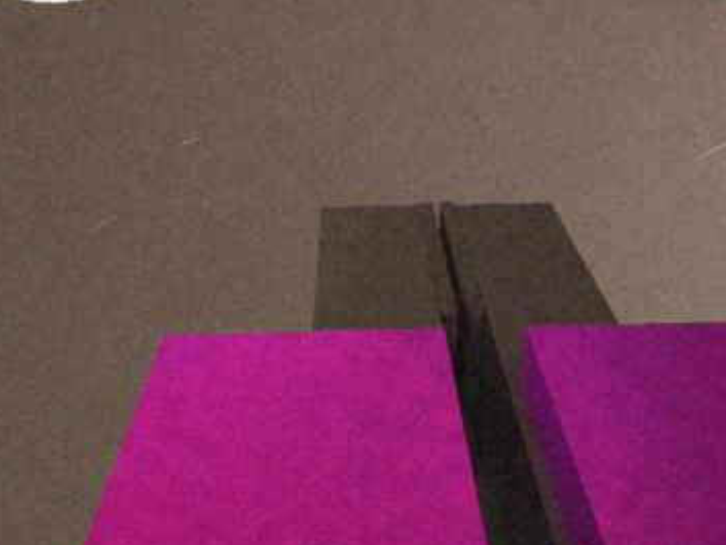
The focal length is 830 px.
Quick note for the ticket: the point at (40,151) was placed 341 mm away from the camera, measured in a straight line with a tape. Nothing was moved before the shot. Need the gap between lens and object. Depth: 341 mm.
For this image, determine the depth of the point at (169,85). Depth: 322 mm.
